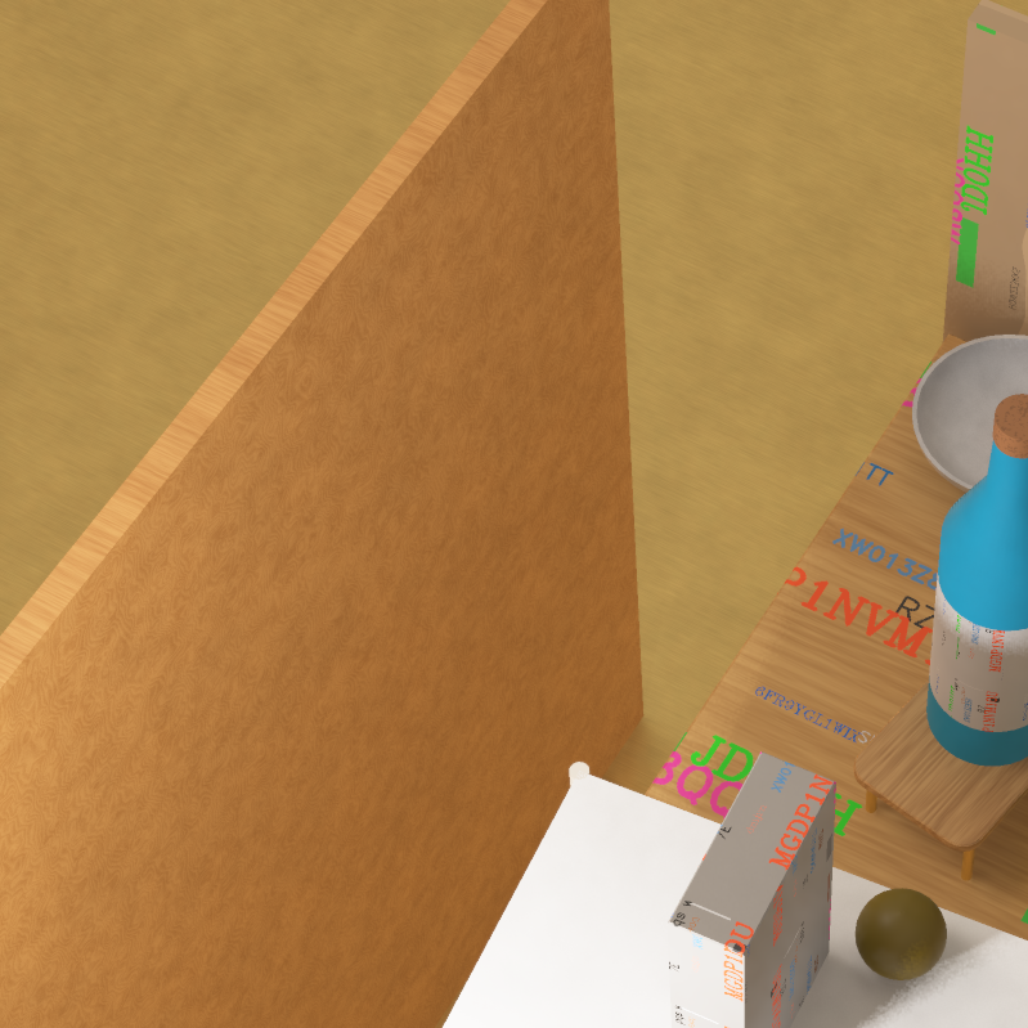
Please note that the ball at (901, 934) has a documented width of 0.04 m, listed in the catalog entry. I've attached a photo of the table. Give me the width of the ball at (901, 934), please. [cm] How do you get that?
Real size = 4.0 cm (given)
No estimate is needed, so the answer is 4.0 cm.
